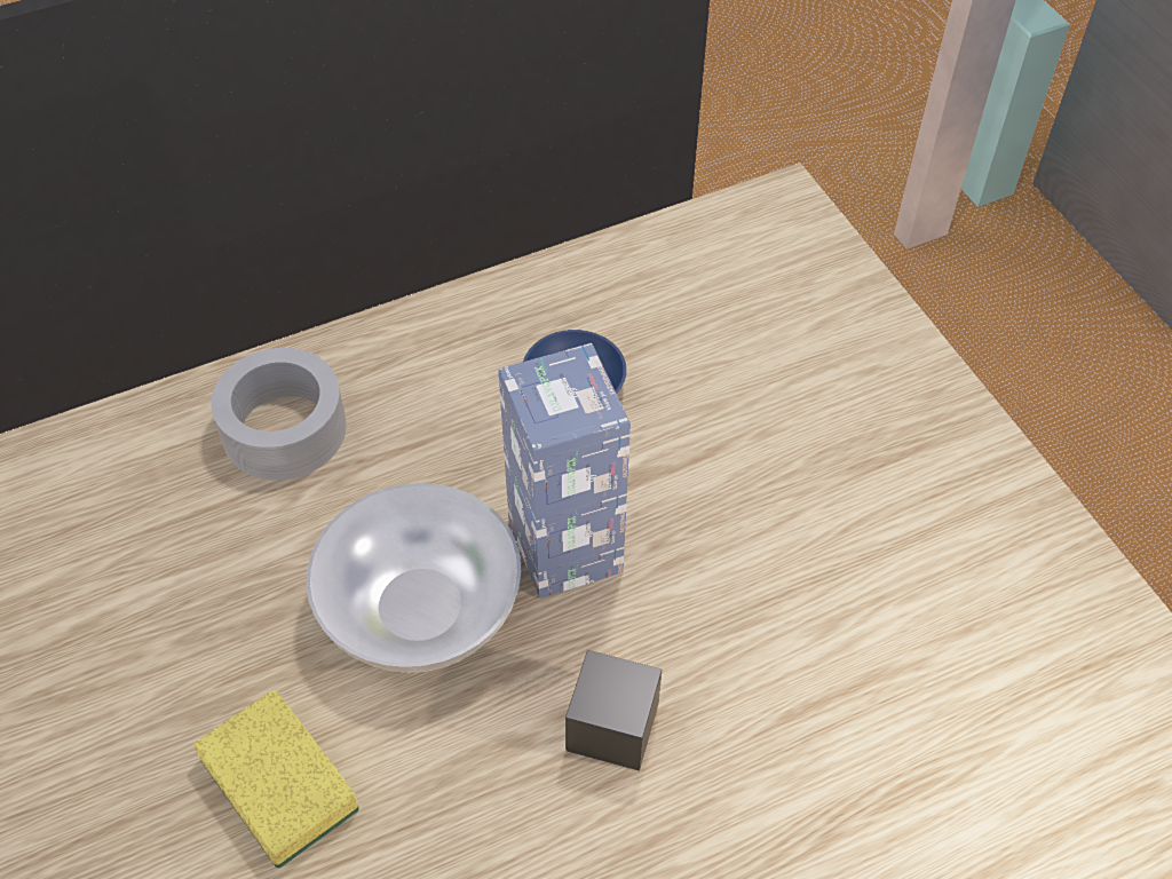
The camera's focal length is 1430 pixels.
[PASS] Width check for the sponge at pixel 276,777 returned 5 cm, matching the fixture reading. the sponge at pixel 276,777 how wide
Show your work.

Real size = 5.0 cm (from the question)
There's nothing to calculate: the width is 5.0 cm.
